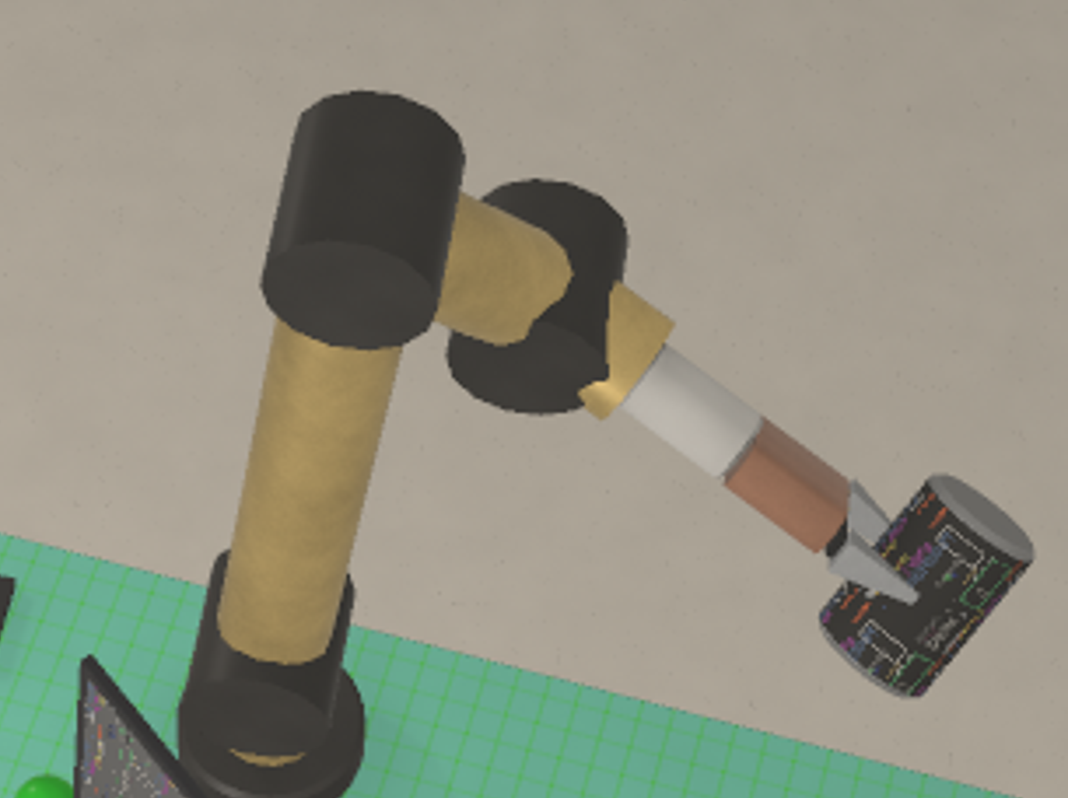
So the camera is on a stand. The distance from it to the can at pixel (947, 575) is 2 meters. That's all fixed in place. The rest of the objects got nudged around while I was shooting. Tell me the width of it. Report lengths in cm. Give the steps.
Depth ≈ 200.0 cm, as given
Edge pixels: (876, 547), (976, 629)
Size in pixels = √((976 − 876)² + (629 − 547)²) = 129 px
Focal length ≈ 3570 px
True size = depth × size in pixels ÷ focal length = 200.0 × 129 ÷ 3570 = 7.2 cm
